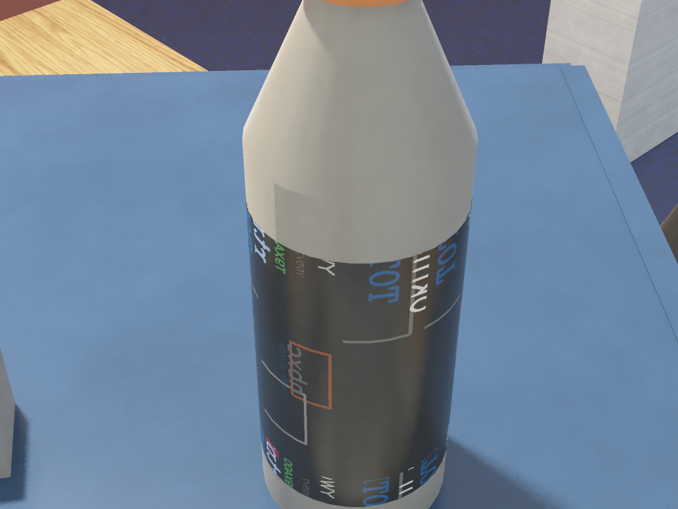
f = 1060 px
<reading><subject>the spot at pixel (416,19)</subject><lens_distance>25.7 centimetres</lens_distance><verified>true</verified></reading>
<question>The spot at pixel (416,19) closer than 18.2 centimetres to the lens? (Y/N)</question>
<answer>N</answer>
